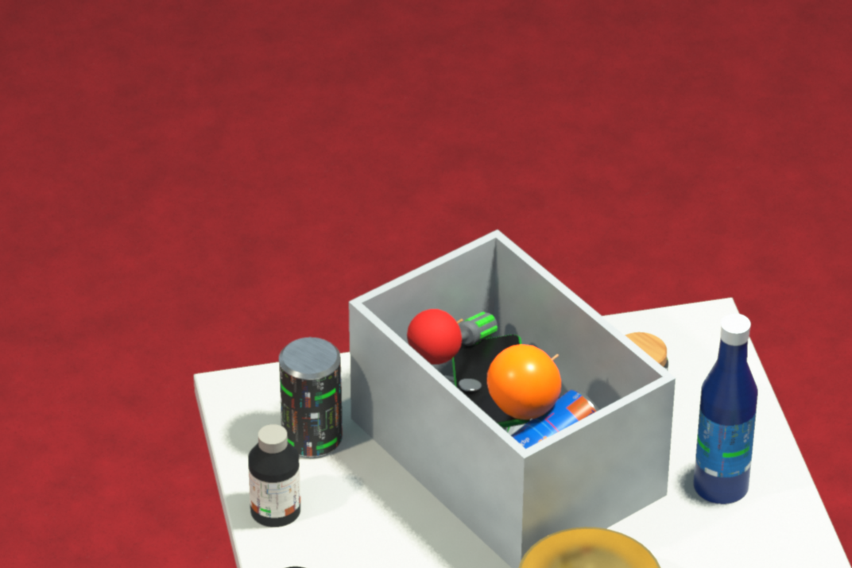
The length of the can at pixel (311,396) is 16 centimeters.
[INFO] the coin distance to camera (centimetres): 412
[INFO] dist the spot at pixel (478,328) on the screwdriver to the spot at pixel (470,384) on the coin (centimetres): 10
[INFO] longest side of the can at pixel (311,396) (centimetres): 16
